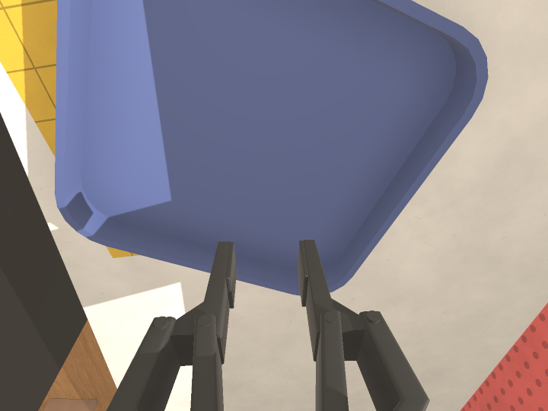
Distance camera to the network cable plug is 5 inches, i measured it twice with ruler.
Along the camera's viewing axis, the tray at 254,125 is 10.5 inches out.
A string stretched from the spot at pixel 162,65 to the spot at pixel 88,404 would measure 102.5 inches.
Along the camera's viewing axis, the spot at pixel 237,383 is 19.8 inches out.
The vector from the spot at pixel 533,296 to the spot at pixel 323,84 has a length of 14.6 inches.
